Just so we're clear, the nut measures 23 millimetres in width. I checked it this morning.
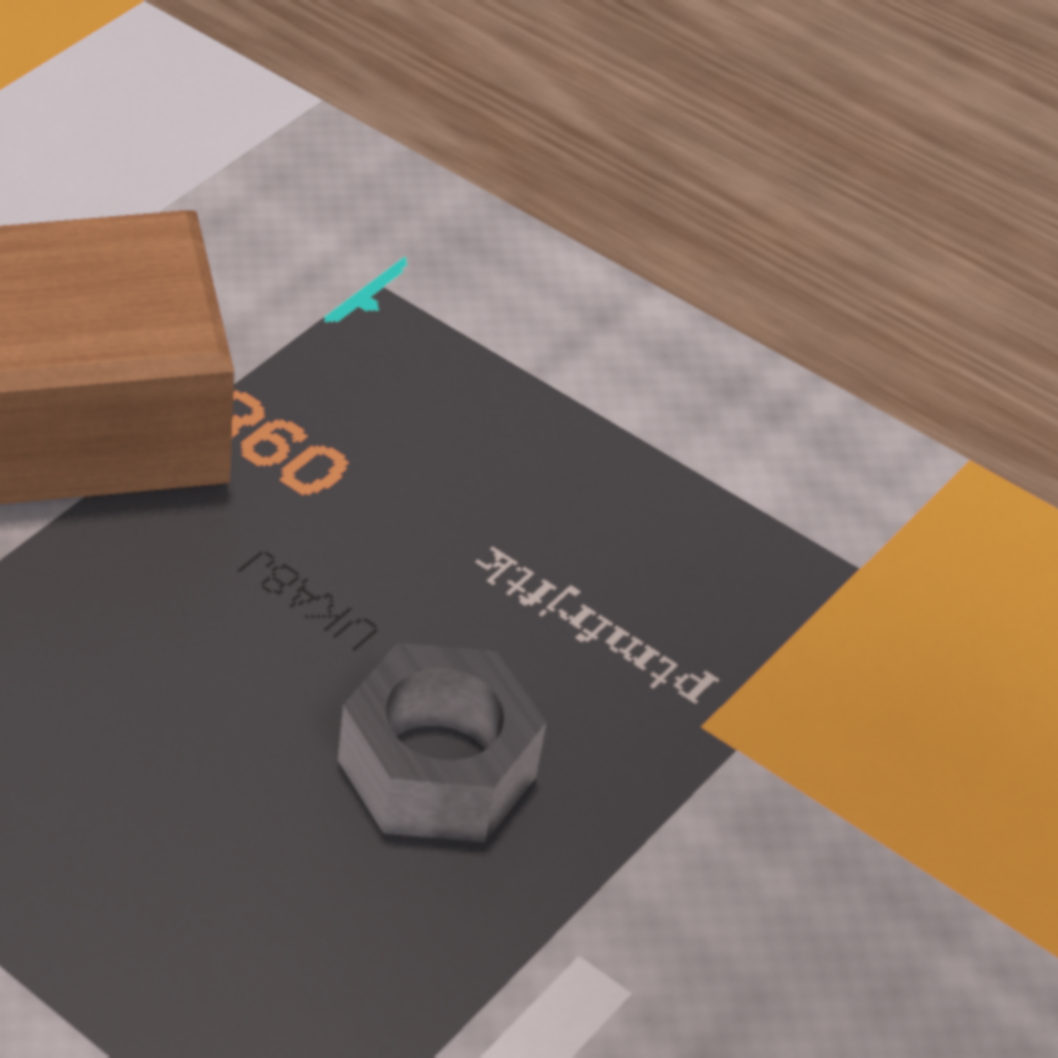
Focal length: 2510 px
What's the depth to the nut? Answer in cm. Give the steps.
Actual size ~ 2.3 cm (from the question)
Edges: (341, 733), (539, 751)
Size in the image = sqrt((539 - 341)**2 + (751 - 733)**2) = 199 px
Distance = focal length * actual size / size in the image = 2510 * 2.3 / 199 = 29.0 cm
